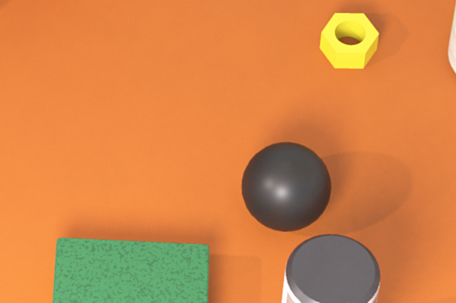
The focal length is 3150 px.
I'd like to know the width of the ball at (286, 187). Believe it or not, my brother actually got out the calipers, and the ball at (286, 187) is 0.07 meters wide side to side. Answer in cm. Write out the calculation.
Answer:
Actual size ≈ 7.0 cm, as given
Answer: 7.0 cm
